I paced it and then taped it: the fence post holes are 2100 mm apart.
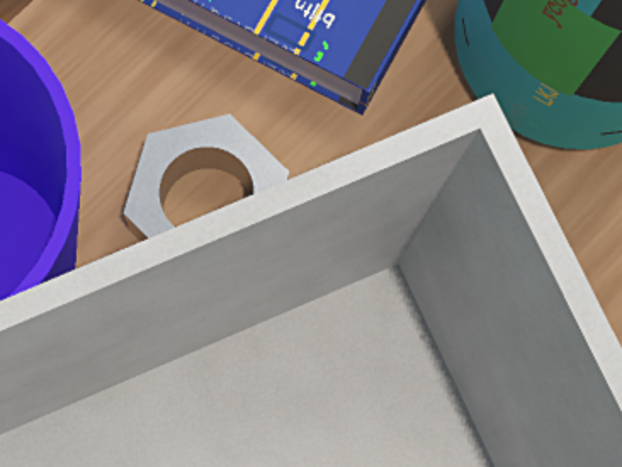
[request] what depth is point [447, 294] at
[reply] 304 mm
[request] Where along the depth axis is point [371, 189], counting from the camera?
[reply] 239 mm
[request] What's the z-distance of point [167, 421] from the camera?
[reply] 330 mm
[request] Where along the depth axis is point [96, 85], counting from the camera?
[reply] 353 mm
